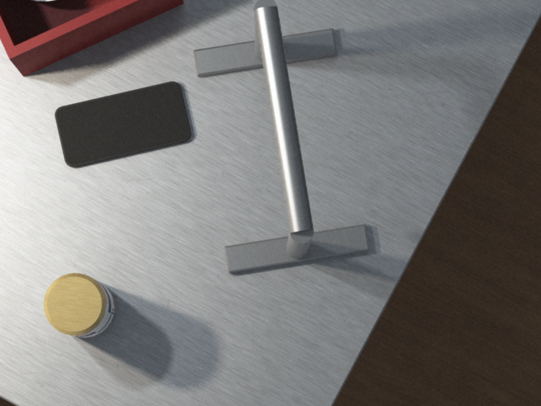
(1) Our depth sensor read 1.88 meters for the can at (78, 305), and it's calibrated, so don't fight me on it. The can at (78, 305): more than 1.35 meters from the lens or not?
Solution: yep
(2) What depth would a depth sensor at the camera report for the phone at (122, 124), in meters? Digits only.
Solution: 2.01
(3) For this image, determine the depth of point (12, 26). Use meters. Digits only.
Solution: 2.02
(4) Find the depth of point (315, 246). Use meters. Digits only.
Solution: 1.99
